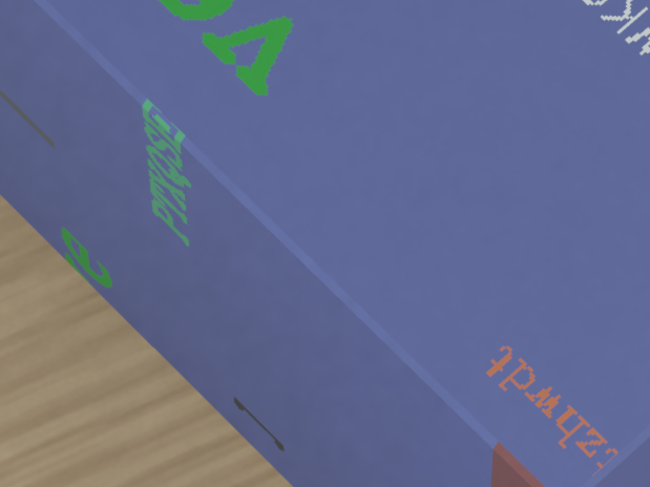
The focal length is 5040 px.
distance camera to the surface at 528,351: 544 millimetres
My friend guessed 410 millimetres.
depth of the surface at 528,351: 544 millimetres
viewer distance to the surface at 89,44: 560 millimetres
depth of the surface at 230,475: 619 millimetres
